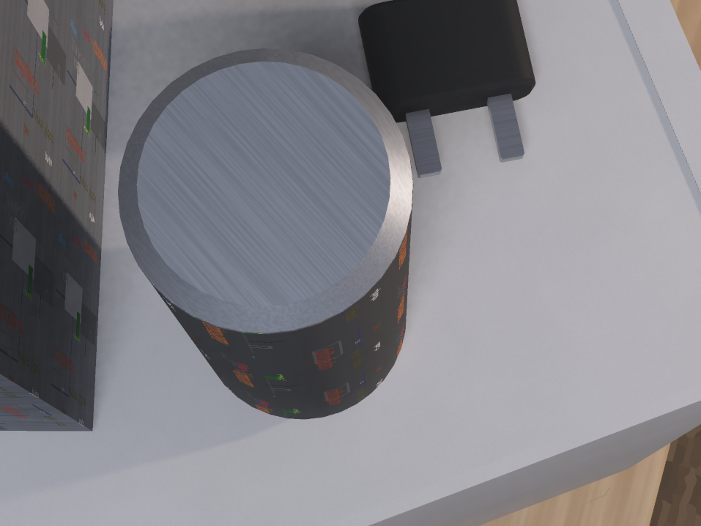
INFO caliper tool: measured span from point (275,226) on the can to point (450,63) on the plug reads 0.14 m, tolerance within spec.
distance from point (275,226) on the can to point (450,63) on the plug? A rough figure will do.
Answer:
0.14 m
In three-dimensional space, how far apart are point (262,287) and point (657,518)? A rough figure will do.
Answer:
Around 1.29 m
